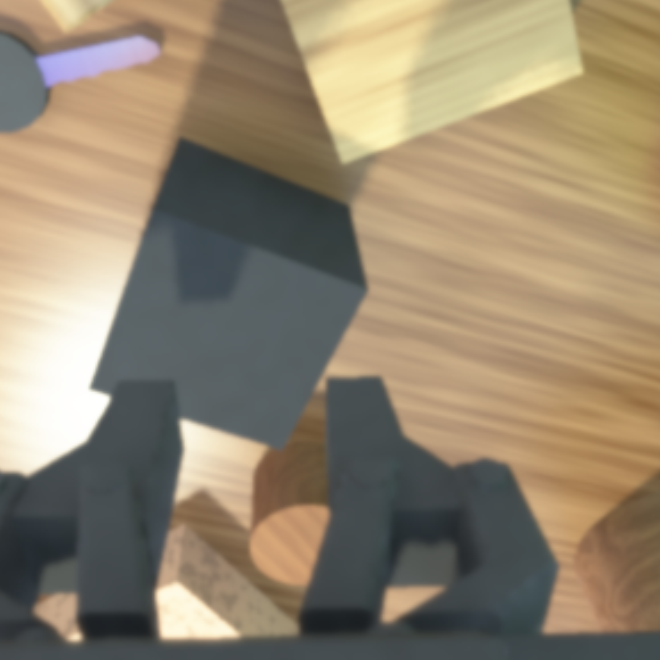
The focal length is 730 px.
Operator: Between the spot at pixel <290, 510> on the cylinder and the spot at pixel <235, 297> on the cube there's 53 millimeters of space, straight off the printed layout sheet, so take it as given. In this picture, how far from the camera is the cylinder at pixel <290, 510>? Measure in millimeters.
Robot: 134 millimeters
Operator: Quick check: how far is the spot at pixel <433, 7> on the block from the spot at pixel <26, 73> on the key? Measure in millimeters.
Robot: 59 millimeters
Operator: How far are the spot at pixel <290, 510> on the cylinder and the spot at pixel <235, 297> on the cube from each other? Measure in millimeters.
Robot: 53 millimeters
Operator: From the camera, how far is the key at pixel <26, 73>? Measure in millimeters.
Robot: 106 millimeters
